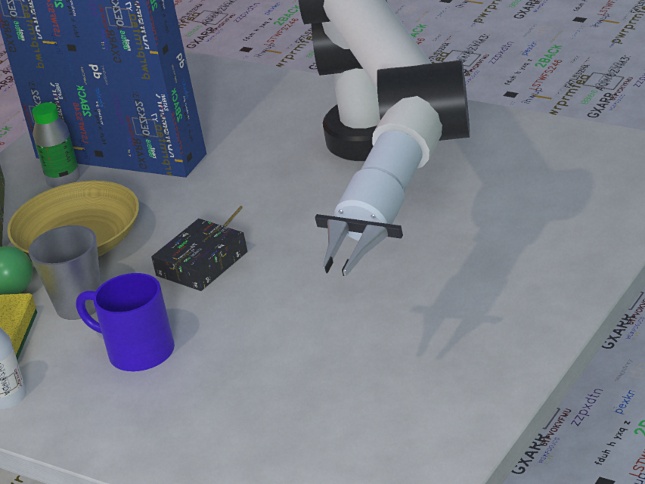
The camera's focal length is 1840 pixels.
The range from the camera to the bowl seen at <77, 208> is 2.2 m.
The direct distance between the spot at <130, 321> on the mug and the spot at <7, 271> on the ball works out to 0.2 m.
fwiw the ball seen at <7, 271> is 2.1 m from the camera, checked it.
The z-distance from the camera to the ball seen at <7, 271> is 2.1 m.
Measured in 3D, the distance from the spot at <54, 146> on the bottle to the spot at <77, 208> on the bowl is 0.1 m.
